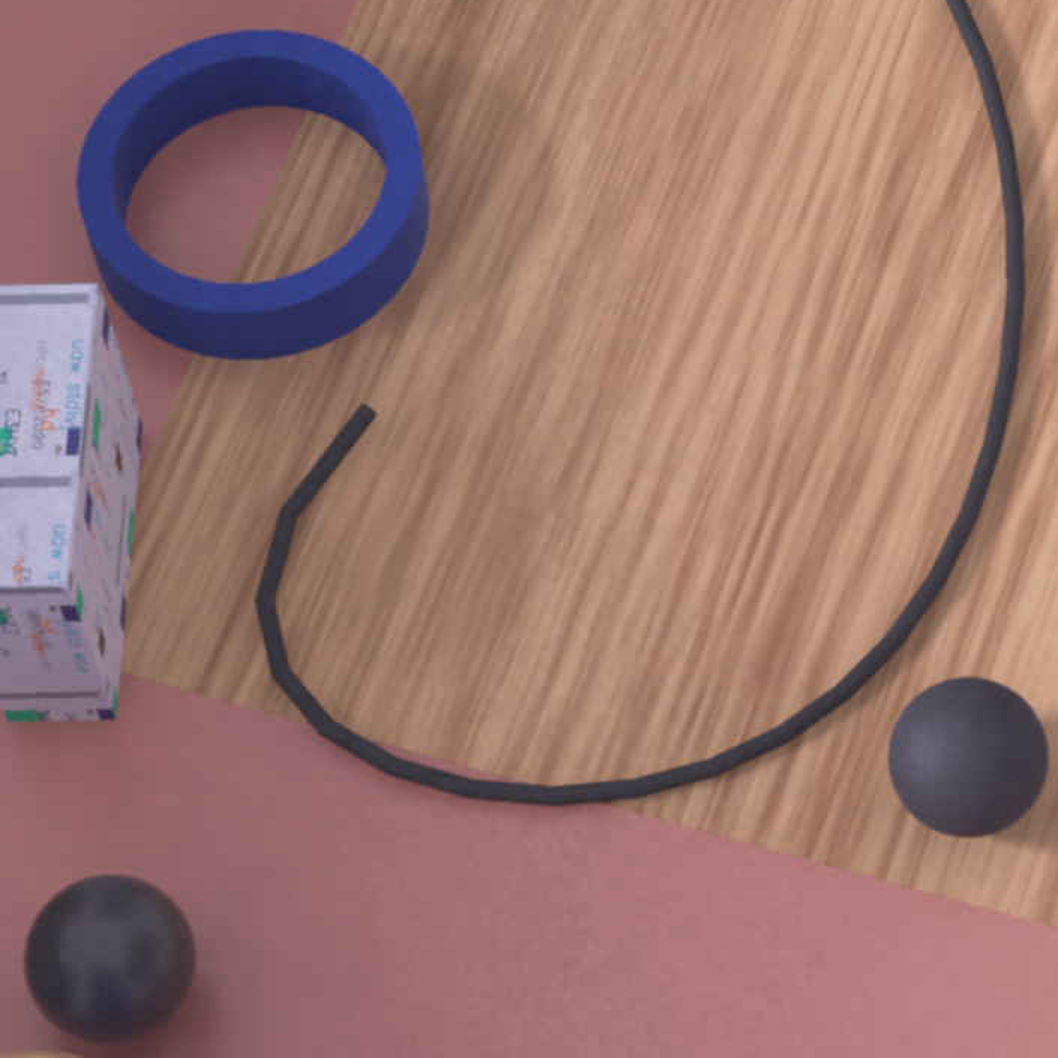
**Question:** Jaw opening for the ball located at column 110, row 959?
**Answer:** 4.2 cm

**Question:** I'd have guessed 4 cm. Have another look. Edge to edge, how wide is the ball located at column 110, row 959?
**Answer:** 4.2 cm

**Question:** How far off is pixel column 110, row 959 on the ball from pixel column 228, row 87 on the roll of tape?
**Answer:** 28.5 cm

